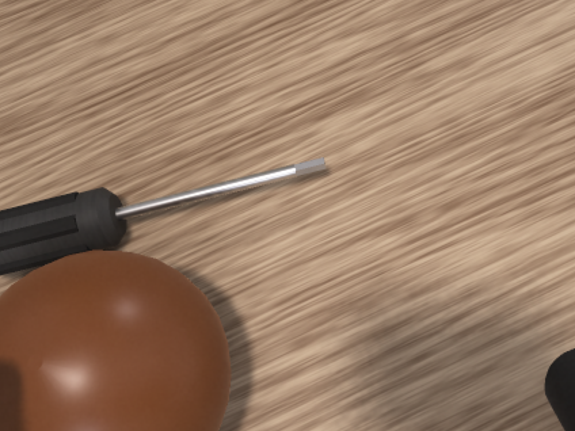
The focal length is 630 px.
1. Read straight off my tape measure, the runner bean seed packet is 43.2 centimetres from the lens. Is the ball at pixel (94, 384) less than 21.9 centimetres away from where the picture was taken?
Yes
